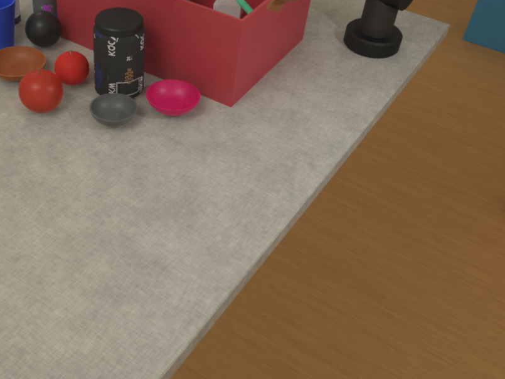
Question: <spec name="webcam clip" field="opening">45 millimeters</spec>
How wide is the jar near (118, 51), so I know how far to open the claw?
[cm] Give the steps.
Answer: Depth ≈ 109.4 cm
Endpoints: (93, 53), (143, 53)
Size in pixels = 143 − 93 = 50 px
Focal length ≈ 650 px
Physical size = depth × size in pixels / focal length = 109.4 × 50 / 650 = 8.4 cm
